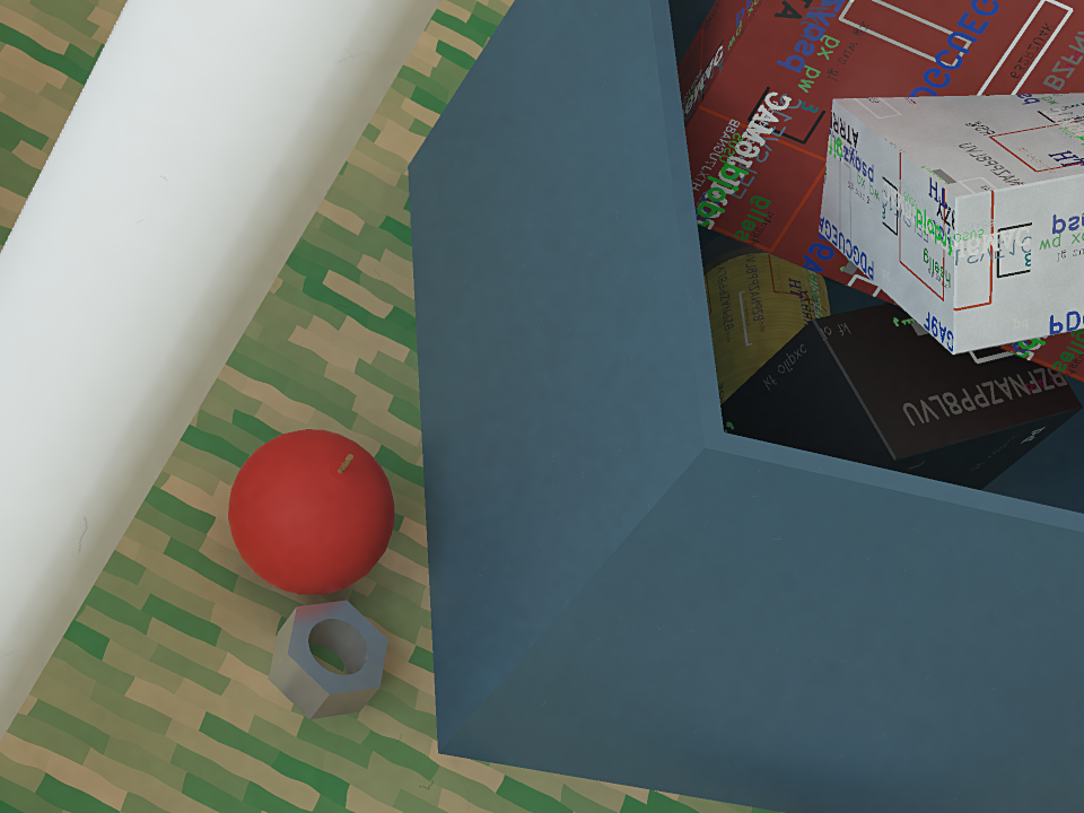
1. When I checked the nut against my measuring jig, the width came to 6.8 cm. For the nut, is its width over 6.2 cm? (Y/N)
Y
